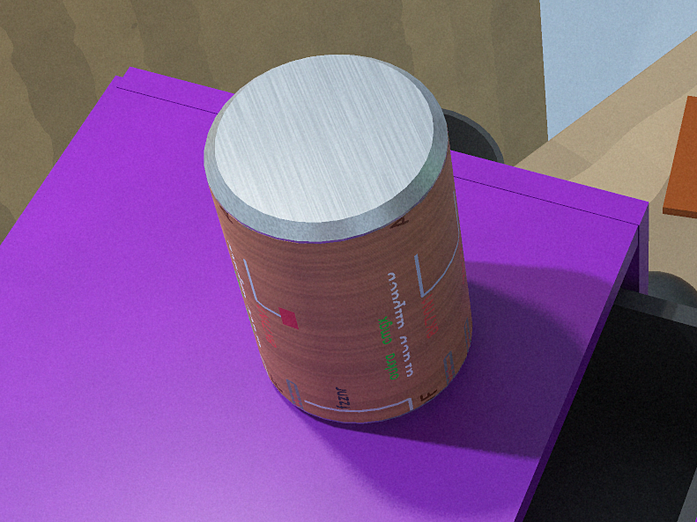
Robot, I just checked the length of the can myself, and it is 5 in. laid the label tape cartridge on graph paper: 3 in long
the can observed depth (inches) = 21
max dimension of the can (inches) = 5
